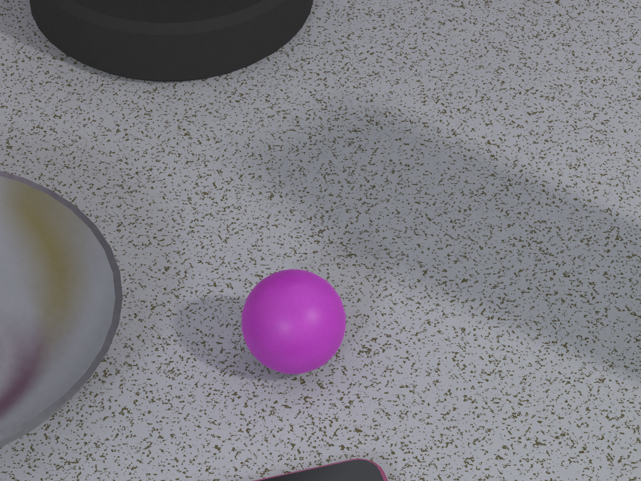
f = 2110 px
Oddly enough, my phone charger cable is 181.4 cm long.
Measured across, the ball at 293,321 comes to 4.2 cm.
